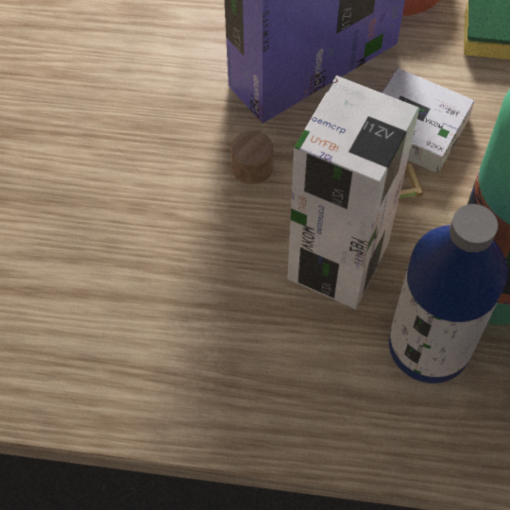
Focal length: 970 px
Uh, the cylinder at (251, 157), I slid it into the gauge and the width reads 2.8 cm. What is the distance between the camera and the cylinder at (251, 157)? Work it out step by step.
True size ≈ 2.8 cm (given)
Edge pixels: (231, 157), (272, 157)
Size in pixels = 272 - 231 = 41 px
Distance from the camera = focal length × true size / size in pixels = 970 × 2.8 / 41 = 66.2 cm
